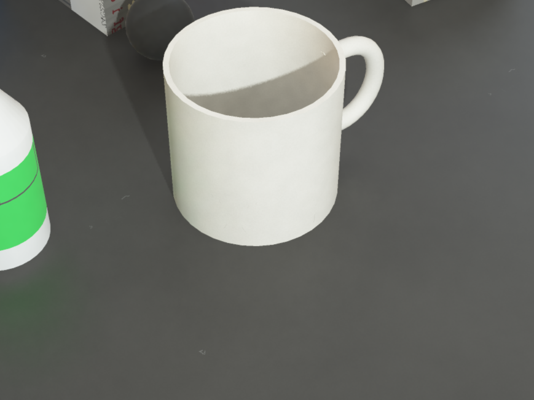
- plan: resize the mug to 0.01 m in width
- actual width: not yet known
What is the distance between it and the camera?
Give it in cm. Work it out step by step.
Actual span ≈ 9.7 cm
Edge pixels: (165, 94), (339, 155)
Span in pixels = sqrt((339 - 165)^2 + (155 - 94)^2) = 184 px
Focal length ≈ 1110 px
Depth = focal length * actual span / span in pixels = 1110 * 9.7 / 184 = 58.5 cm
